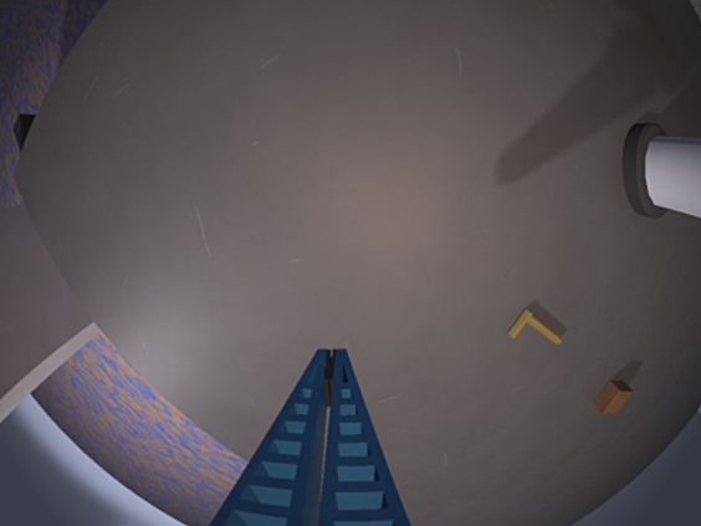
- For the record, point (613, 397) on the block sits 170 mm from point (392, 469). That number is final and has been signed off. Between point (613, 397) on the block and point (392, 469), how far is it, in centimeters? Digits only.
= 17
